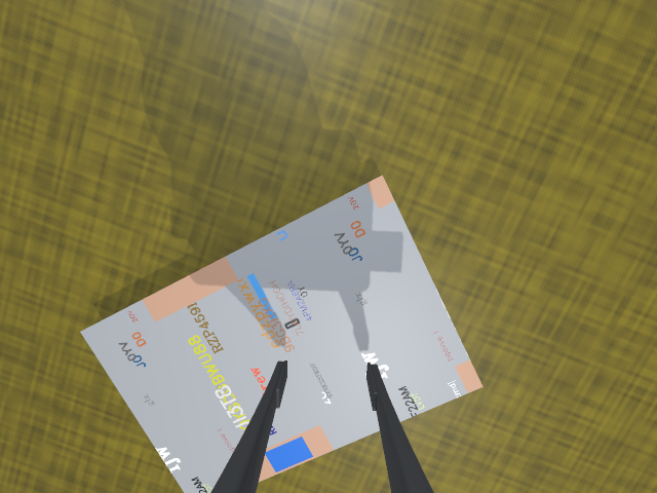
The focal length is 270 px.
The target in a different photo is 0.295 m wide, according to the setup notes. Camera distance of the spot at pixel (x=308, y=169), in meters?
0.187
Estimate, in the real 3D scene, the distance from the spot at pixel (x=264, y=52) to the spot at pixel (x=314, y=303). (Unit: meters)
0.168
